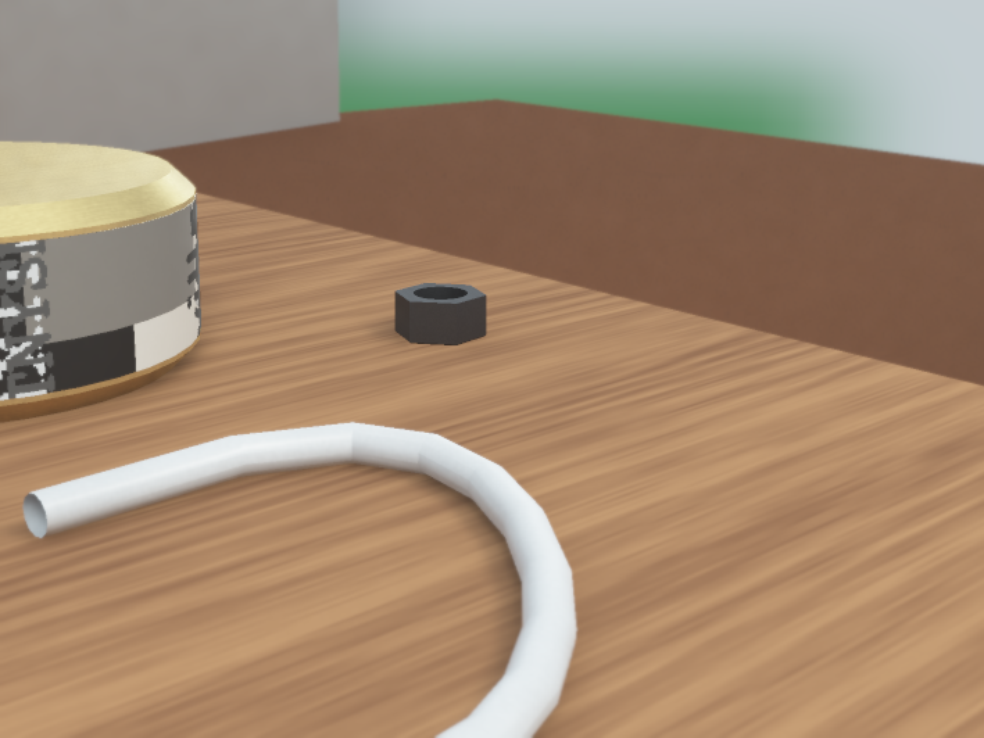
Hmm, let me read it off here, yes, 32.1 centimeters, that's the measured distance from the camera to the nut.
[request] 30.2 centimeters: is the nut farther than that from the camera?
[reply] Yes.
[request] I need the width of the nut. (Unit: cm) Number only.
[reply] 2
